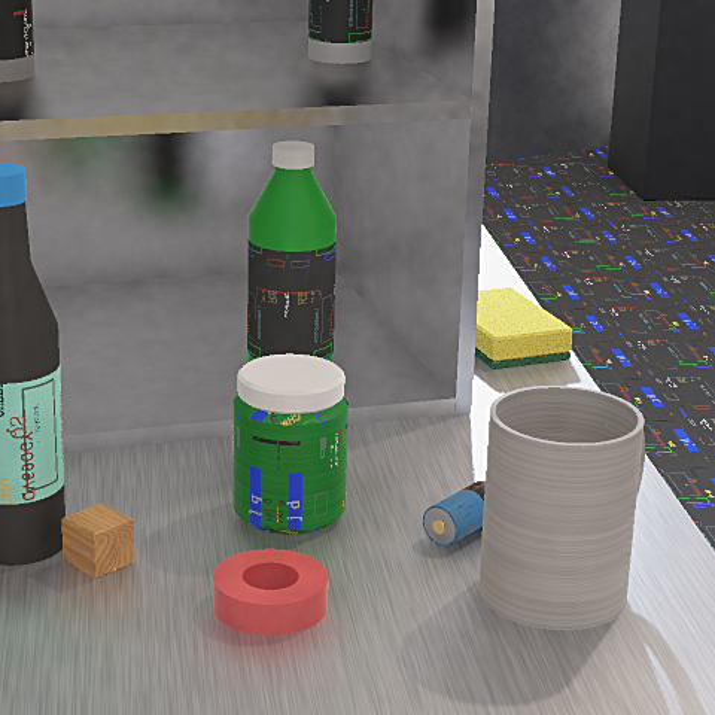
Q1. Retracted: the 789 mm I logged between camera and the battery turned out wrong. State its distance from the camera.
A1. 1022 mm

